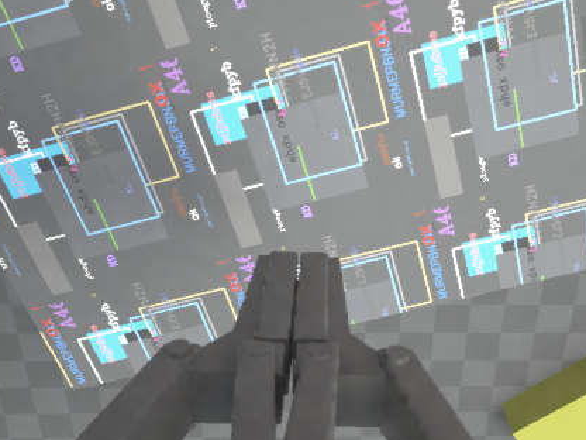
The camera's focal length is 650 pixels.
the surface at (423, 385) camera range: 0.119 metres
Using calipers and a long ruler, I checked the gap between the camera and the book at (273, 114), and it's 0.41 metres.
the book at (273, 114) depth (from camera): 0.41 metres
